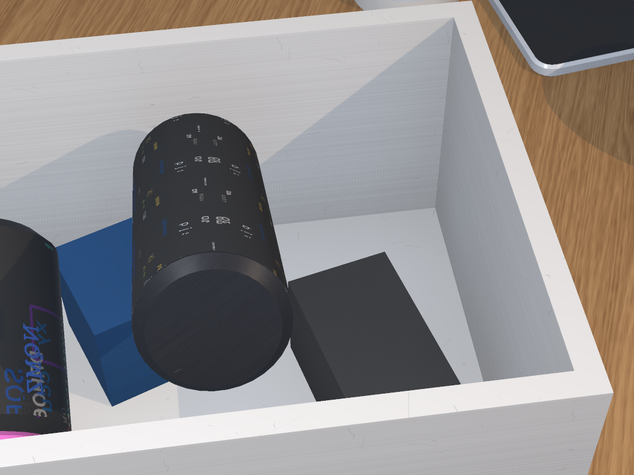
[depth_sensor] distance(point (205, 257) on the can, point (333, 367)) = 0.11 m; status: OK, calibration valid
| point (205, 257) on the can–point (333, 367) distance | 0.11 m |
